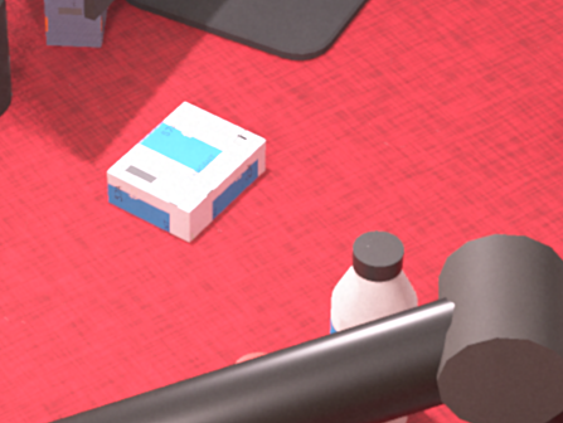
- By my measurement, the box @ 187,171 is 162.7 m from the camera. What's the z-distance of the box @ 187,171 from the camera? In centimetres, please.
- It looks closer to 162.7cm, so I'd double-check that 162.7 m.
